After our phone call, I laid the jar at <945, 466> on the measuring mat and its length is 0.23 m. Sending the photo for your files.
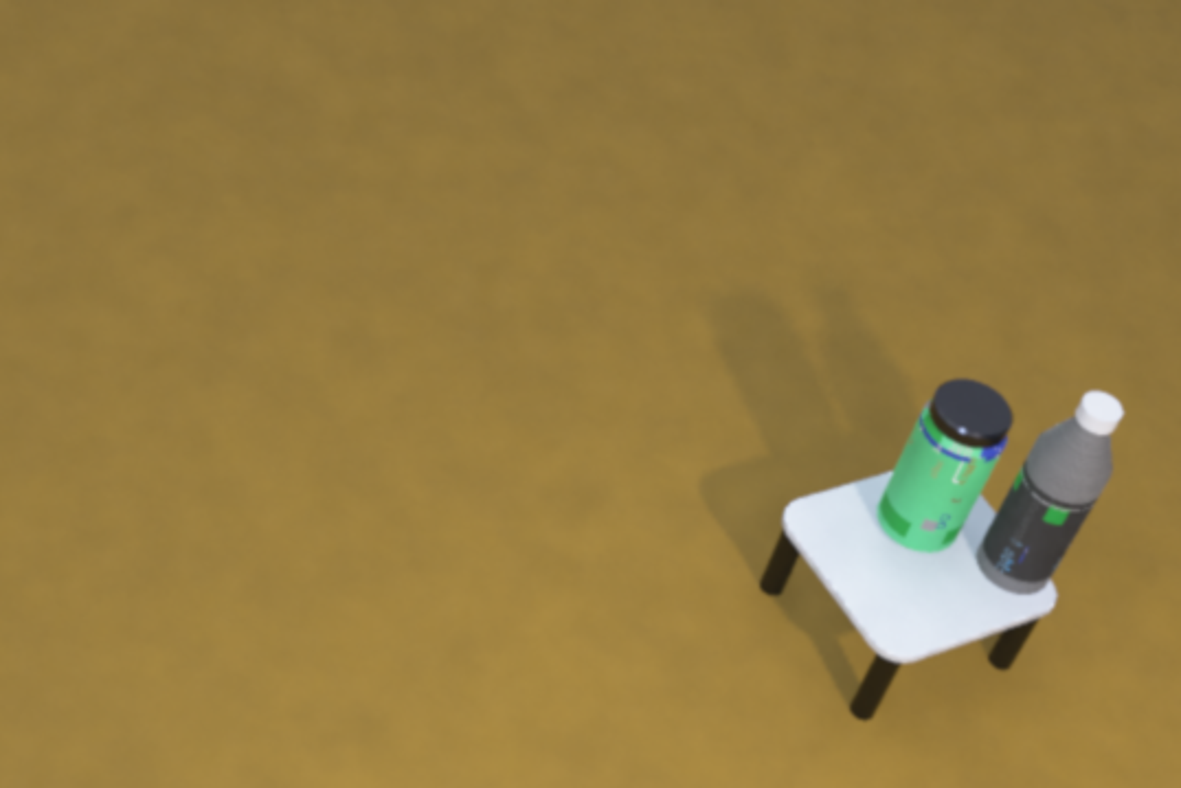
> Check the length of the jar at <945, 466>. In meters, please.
I'll go with the given 0.23 m.
